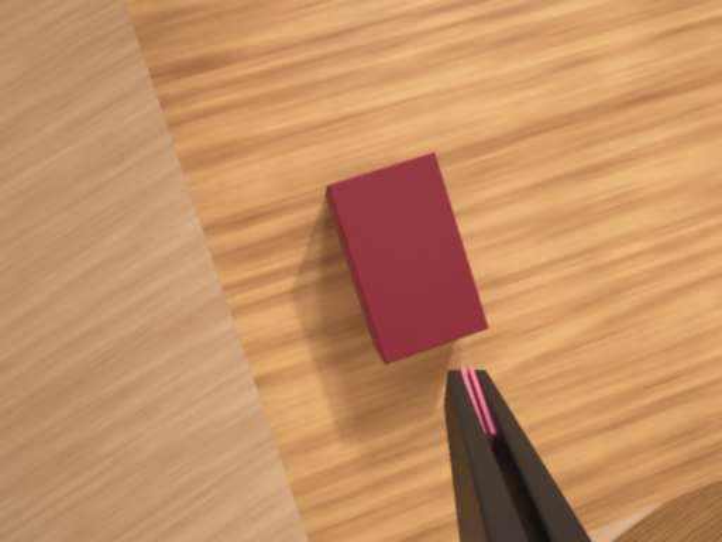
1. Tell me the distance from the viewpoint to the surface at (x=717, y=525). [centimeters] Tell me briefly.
It's about 125 cm away.
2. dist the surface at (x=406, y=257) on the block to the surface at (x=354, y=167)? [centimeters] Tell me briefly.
That's roughly 6.3 cm.
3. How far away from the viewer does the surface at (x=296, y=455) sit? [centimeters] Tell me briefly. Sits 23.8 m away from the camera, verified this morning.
That 23.8 m doesn't fit this picture. I'd estimate 23.8 cm.
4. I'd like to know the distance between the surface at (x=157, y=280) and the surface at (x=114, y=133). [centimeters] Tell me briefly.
About 7.5 cm.
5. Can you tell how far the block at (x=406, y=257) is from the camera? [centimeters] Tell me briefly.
Estimated at 20.2 cm.
